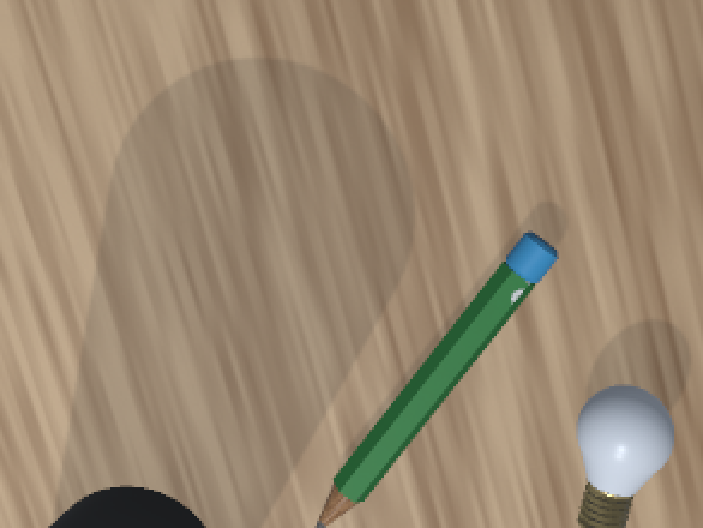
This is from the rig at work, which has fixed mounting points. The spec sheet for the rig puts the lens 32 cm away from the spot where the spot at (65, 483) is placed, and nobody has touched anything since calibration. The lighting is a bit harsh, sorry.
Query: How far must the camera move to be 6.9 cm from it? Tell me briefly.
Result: That would be 25.1 cm.
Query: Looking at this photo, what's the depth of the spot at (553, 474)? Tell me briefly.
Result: Depth: 30.6 cm.
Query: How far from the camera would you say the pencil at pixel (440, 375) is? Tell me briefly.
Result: Depth: 29.1 cm.
